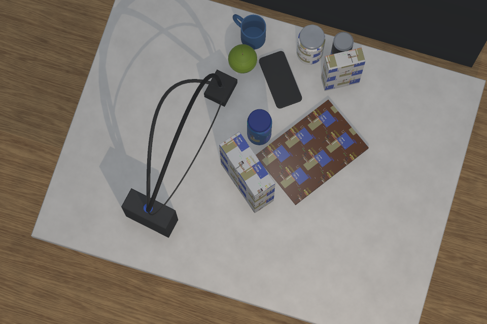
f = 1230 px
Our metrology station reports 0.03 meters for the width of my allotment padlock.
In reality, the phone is 0.07 meters wide.
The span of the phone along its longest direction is 0.15 meters.
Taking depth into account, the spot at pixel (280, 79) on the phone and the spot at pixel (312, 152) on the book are 0.22 meters apart.
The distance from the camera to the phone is 3.32 meters.
